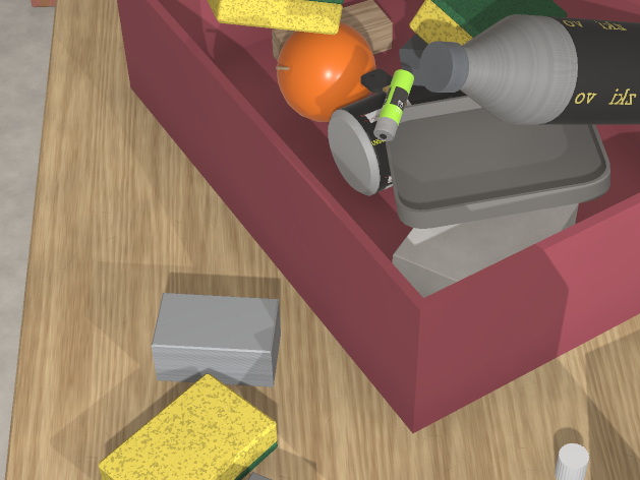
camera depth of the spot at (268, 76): 109.4 centimeters
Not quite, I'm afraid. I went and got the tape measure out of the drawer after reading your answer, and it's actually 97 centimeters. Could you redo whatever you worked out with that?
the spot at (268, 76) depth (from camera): 97 centimeters
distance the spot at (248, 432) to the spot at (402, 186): 17.5 centimeters
